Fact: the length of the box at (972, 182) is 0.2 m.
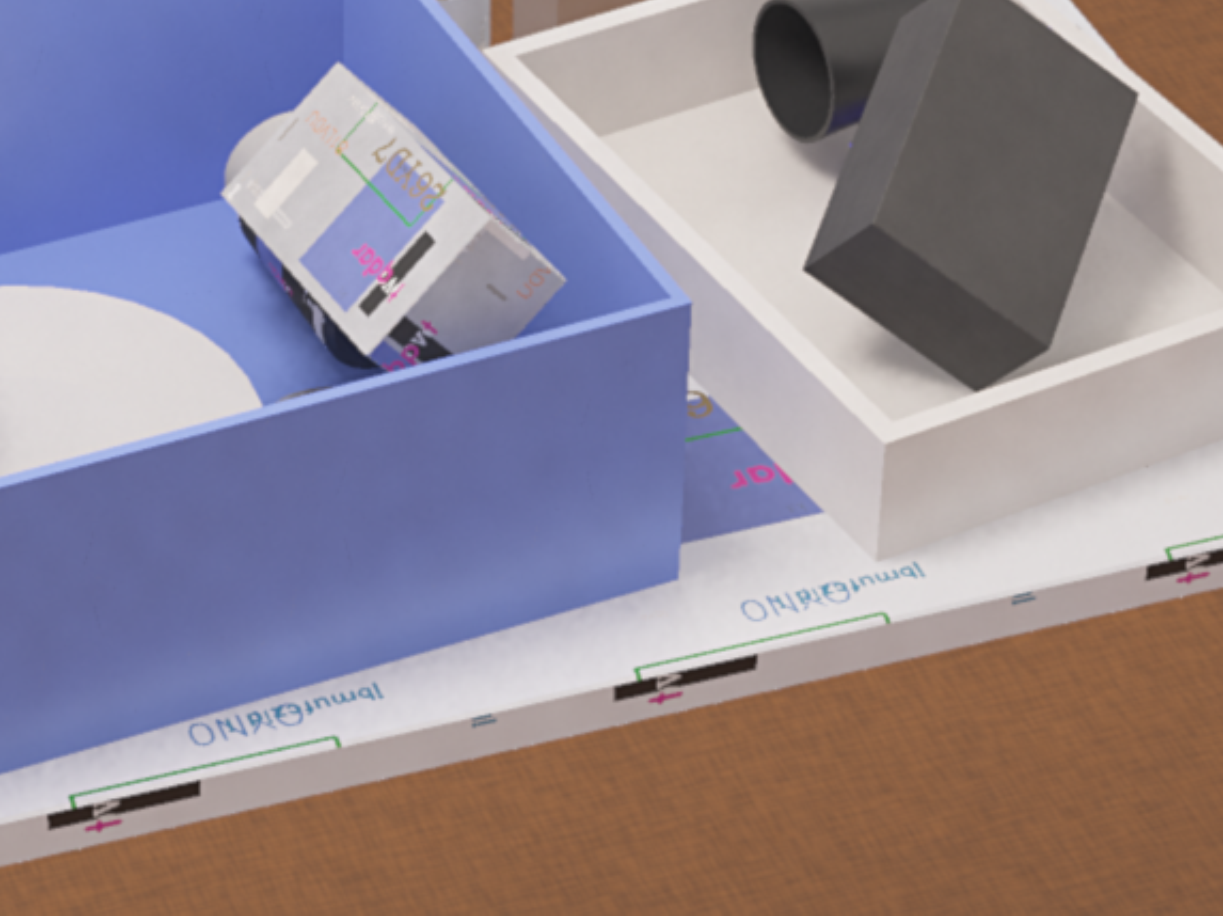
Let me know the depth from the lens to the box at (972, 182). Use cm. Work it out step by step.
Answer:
Actual size = 20.0 cm (as stated)
Edge pixels: (911, 344), (1039, 20)
Size in the image = √((1039 − 911)² + (344 − 20)²) = 348 px
Focal length ≈ 5260 px
Distance from the camera = focal length × actual size / size in the image = 5260 × 20.0 / 348 = 302.3 cm
